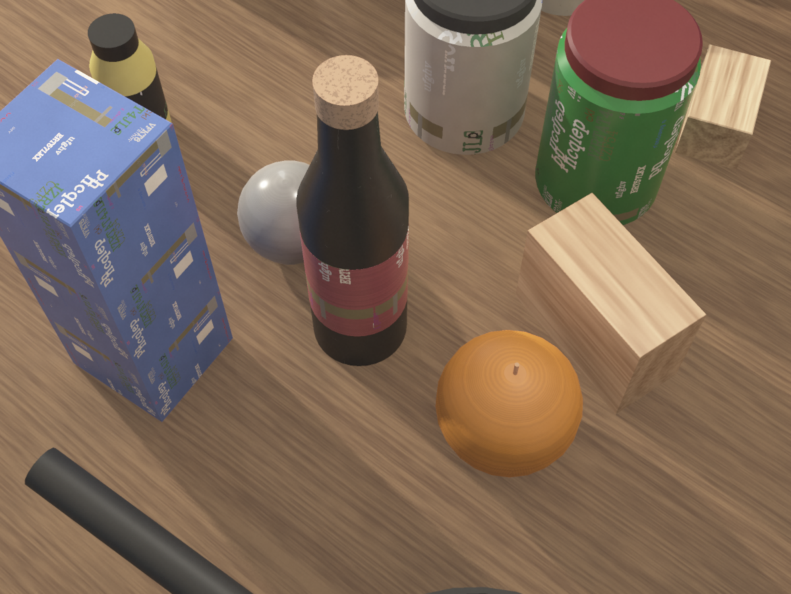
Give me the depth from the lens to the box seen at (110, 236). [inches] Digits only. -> 19.7
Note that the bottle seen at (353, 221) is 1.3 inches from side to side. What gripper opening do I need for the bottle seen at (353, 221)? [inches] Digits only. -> 1.3
